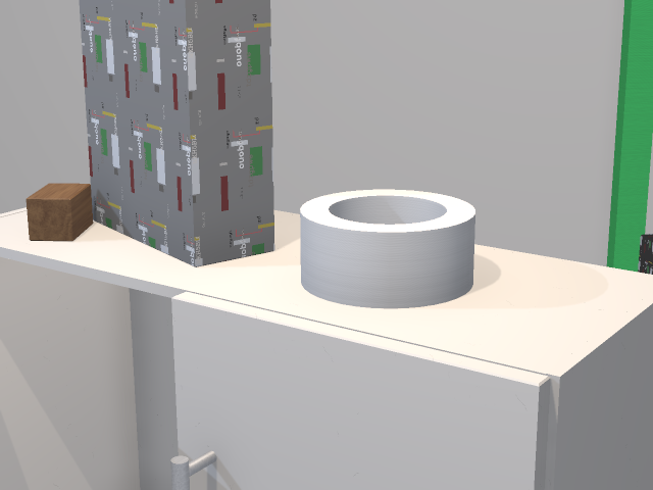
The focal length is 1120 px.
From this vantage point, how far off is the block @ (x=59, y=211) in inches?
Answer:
approx. 32.3in
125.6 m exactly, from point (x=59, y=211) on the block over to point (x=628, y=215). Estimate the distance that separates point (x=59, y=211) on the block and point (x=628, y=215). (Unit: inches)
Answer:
That 125.6 m doesn't fit this picture. I'd estimate 125.6in.
